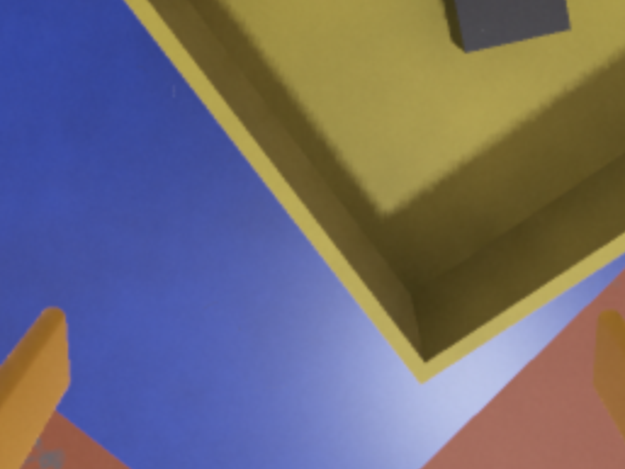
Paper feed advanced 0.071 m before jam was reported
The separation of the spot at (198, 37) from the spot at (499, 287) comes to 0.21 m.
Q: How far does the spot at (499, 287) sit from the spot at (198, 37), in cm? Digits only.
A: 21
